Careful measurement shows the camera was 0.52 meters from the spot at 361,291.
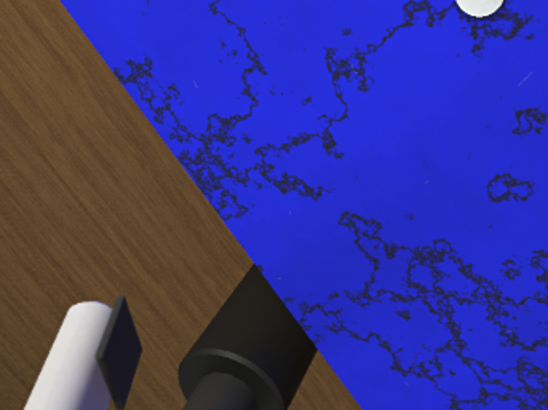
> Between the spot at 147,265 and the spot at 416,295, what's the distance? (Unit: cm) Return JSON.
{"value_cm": 134.9}
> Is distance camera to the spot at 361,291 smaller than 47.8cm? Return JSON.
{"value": false}
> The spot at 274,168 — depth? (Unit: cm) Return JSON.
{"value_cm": 49.3}
